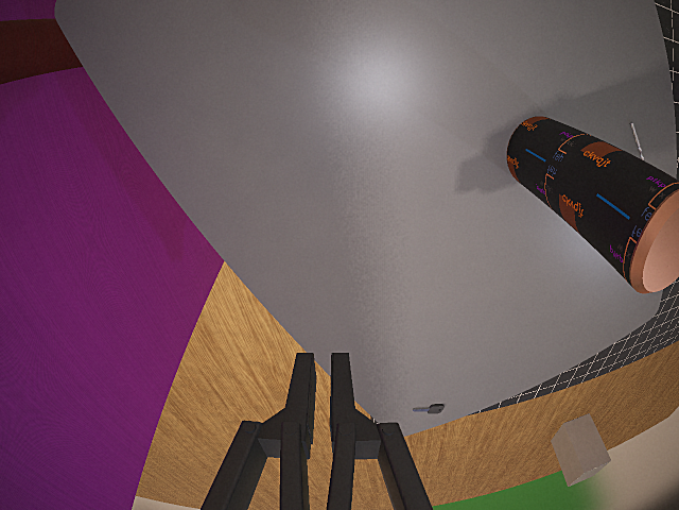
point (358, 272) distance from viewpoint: 0.256m
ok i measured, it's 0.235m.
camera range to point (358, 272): 0.235m
